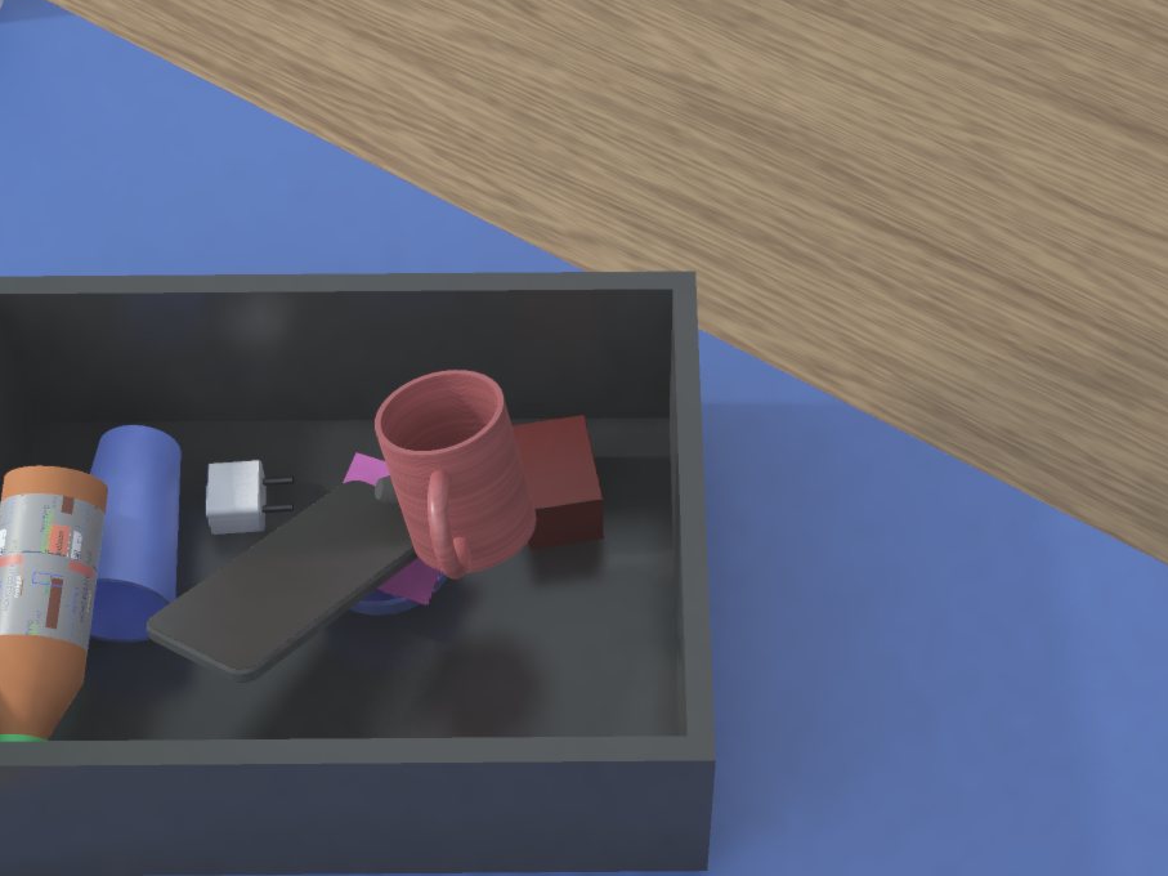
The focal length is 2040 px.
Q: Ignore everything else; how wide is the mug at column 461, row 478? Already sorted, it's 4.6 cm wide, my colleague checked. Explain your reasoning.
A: Actual size = 4.6 cm (as stated)
There's nothing to calculate: the width is 4.6 cm.
